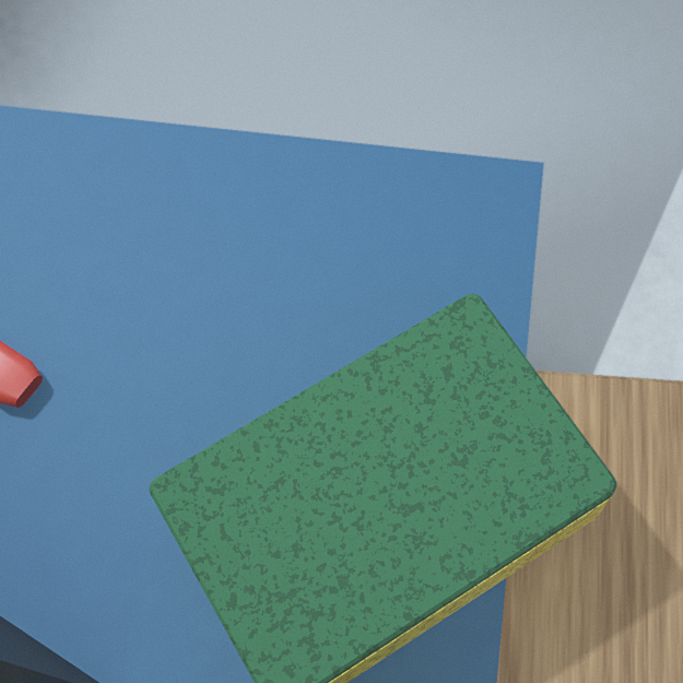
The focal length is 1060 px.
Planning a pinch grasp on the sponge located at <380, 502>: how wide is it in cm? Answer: 7.6 cm.
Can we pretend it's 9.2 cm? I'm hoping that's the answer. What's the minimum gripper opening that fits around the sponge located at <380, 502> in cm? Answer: 7.6 cm.
